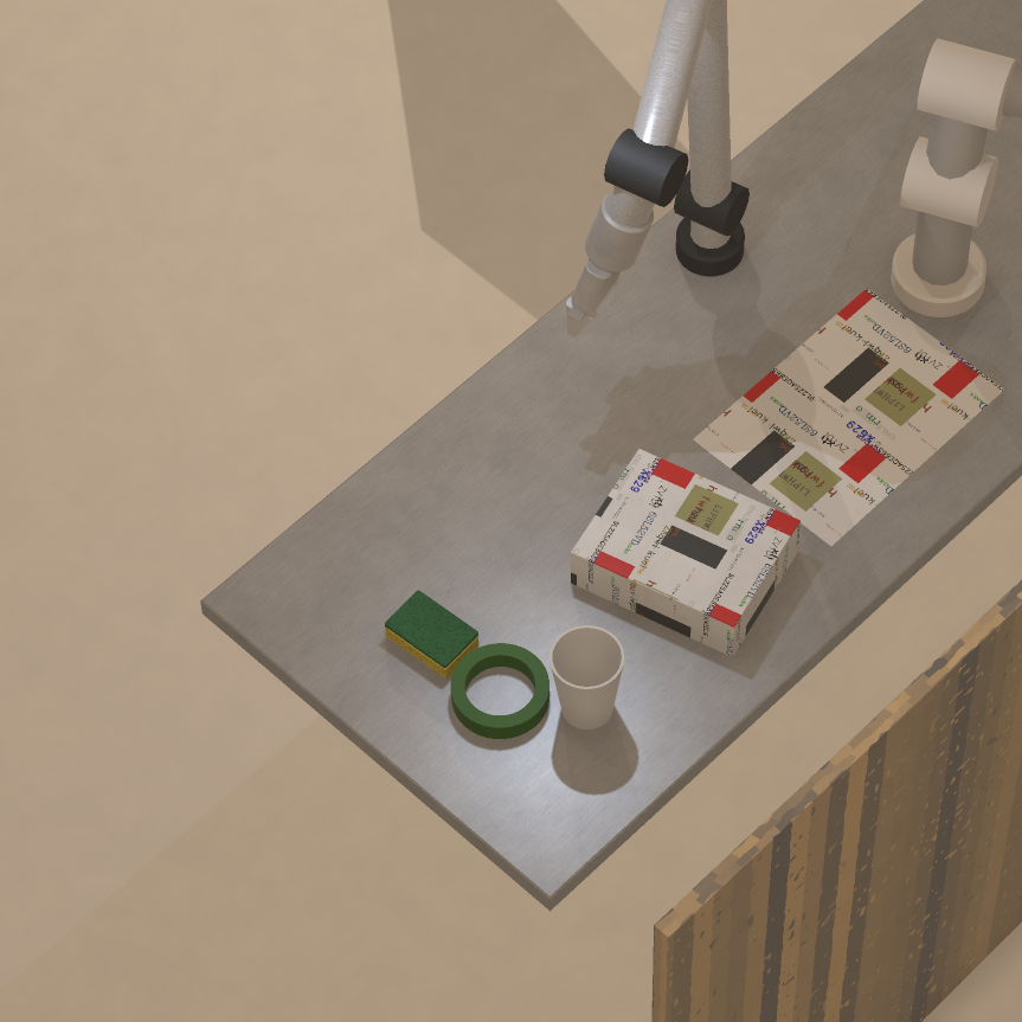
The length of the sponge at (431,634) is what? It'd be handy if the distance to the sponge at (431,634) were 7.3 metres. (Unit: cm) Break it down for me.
Depth ≈ 416.9 cm
Endpoints: (398, 610), (464, 656)
Apparent size = √((464 − 398)² + (656 − 610)²) = 80 px
Focal length ≈ 3850 px
True size = depth × apparent size / focal length = 416.9 × 80 / 3850 = 8.7 cm
